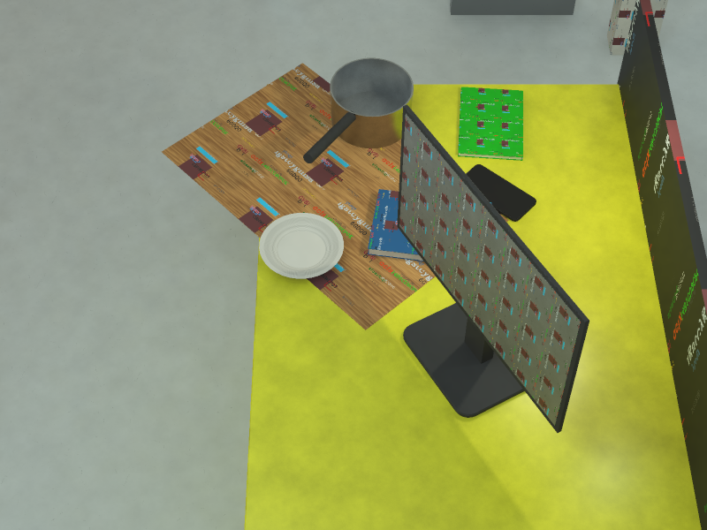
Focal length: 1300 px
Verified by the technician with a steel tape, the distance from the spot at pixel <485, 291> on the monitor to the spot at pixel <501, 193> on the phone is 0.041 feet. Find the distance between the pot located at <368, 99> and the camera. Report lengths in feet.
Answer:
About 9 feet.
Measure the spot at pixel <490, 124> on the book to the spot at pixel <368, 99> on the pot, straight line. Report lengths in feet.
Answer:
About 0.9 feet.
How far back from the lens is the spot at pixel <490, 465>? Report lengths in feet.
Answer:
About 7.3 feet.
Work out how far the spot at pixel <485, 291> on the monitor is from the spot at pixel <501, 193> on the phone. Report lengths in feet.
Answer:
Roughly 1.5 feet. The 0.041 feet figure must have the wrong number or unit.
